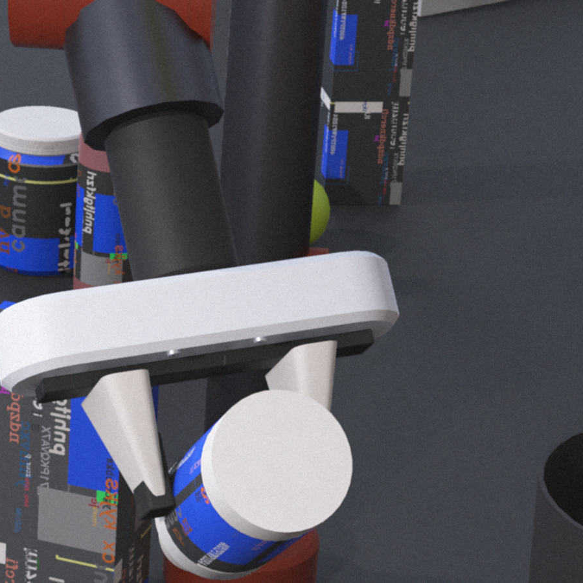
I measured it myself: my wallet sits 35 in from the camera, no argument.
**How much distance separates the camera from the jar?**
About 78.8 in.

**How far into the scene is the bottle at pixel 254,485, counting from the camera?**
About 35.5 in.

